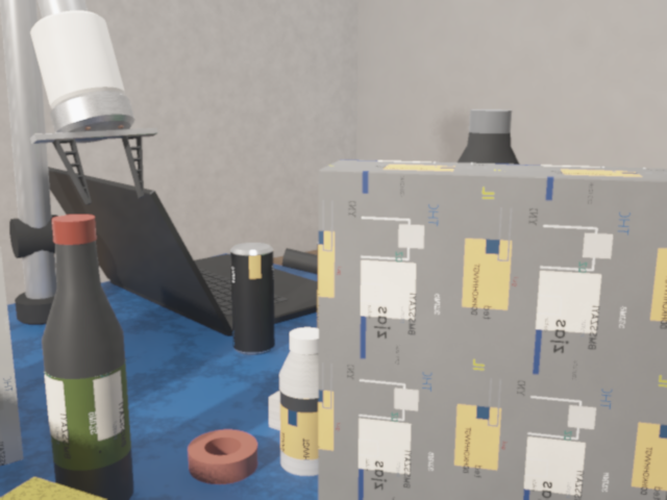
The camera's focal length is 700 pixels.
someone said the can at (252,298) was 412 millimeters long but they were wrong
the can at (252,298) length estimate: 138 millimeters.
